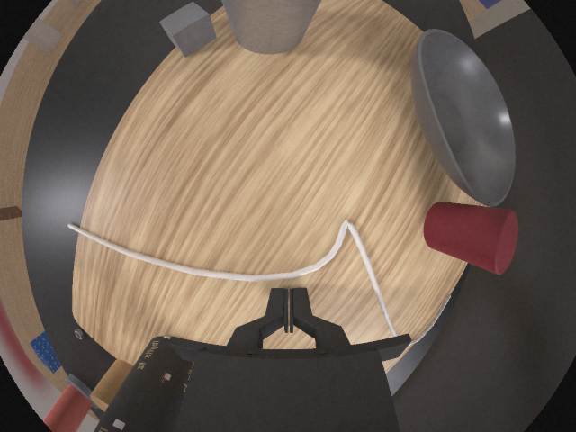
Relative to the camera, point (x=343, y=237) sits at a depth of 13.1 cm.
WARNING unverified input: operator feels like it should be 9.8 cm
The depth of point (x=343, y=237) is 13.1 cm.
